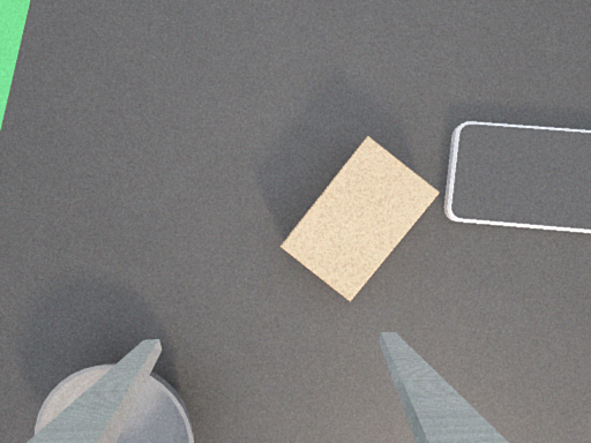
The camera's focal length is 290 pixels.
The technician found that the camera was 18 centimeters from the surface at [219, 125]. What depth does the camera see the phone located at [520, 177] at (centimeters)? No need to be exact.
17 centimeters

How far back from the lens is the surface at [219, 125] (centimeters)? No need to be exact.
18 centimeters

